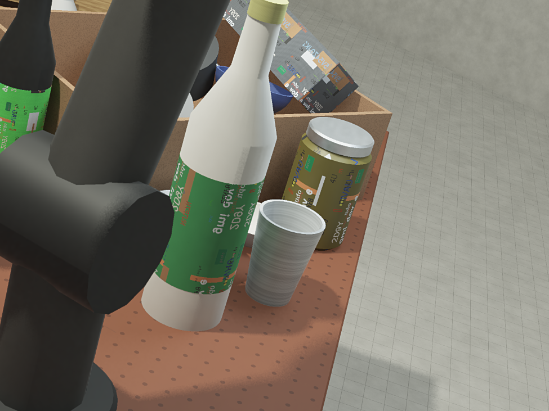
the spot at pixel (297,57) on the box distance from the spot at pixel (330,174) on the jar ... 21 centimetres.
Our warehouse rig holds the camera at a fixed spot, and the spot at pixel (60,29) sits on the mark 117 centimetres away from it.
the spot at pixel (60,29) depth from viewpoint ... 117 centimetres.
